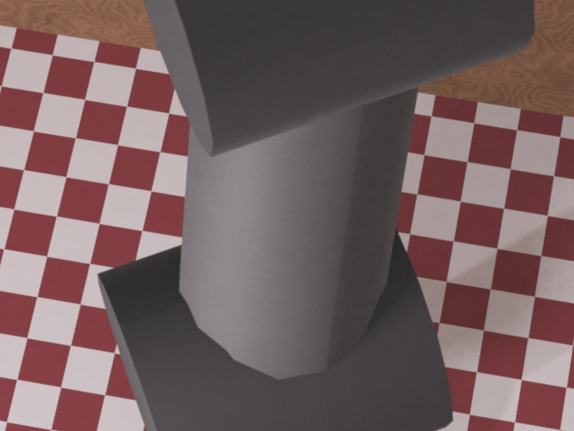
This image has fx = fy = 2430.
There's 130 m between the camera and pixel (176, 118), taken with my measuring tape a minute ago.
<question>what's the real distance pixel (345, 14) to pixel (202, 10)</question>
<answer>Around 3.5 cm, point to point.</answer>
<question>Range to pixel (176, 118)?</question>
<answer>I think there's been a mix-up: it looks like 129 cm, not 130 m.</answer>
